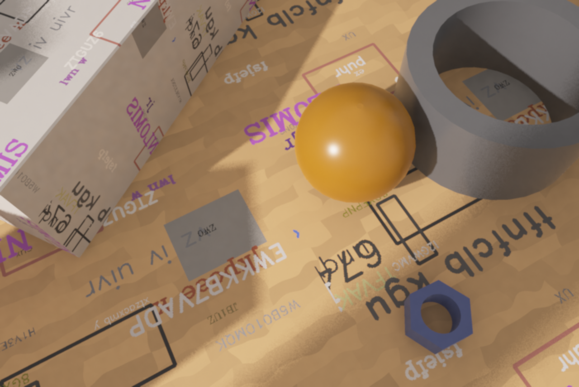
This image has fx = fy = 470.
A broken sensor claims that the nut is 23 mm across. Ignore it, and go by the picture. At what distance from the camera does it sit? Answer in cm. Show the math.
Real span ≈ 3.2 cm
Opposite edges: (405, 333), (469, 299)
Apparent span = √((469 - 405)² + (333 - 299)²) = 72 px
Depth = focal length · real span / apparent span = 470 · 3.2 / 72 = 20.9 cm
